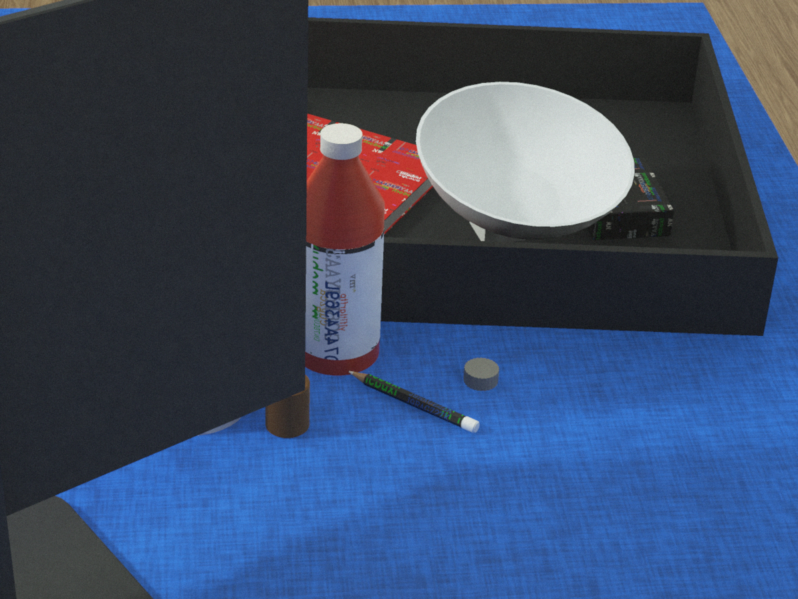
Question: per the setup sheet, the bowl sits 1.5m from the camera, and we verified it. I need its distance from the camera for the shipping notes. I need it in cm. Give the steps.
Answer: Distance ≈ 150.0 cm, as given
There's nothing to calculate: the depth is 150.0 cm.
